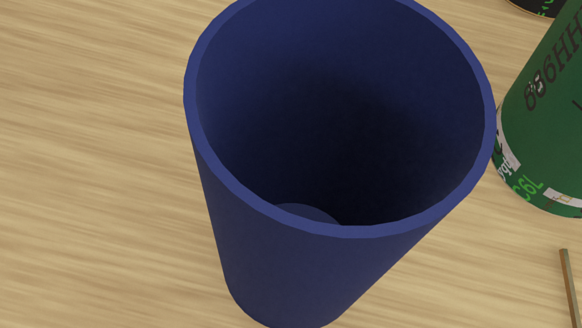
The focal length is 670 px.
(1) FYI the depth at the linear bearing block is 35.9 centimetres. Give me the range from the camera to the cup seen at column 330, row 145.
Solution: Approximately 24 centimetres.
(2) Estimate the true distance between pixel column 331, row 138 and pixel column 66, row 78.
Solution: Approximately 13.1 centimetres.
